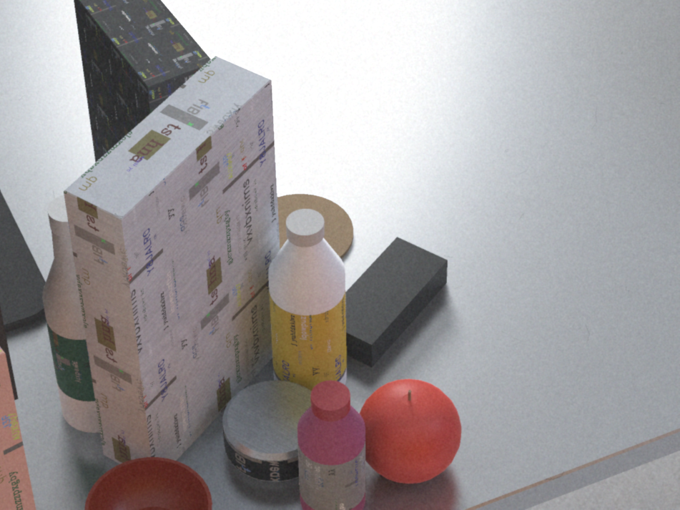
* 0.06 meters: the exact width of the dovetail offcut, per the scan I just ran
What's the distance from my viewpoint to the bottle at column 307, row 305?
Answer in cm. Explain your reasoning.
True span ≈ 6.0 cm
Endpoints: (269, 300), (344, 299)
Span in the image = sqrt((344 - 269)^2 + (300 - 299)^2) = 75 px
Focal length ≈ 1930 px
Depth = focal length * true span / span in the image = 1930 * 6.0 / 75 = 154.4 cm
